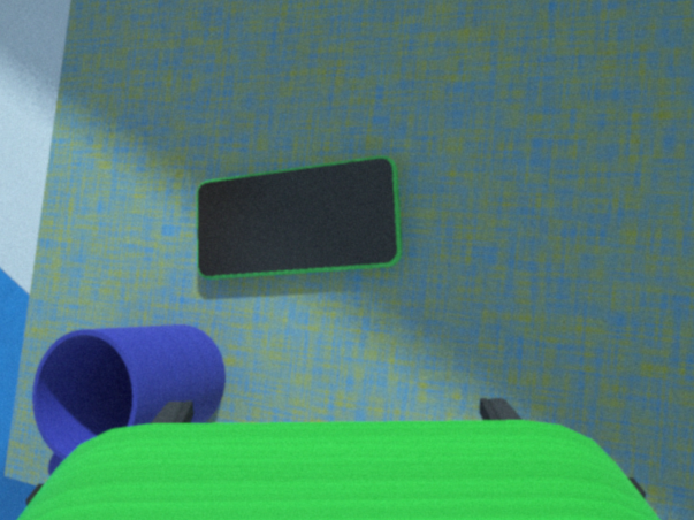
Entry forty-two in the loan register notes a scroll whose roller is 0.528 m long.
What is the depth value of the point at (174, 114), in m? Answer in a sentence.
The camera sees the point at (174, 114) at a depth of 0.39 m.

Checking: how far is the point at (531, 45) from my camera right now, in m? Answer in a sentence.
The point at (531, 45) has a depth from the camera of 0.311 m.

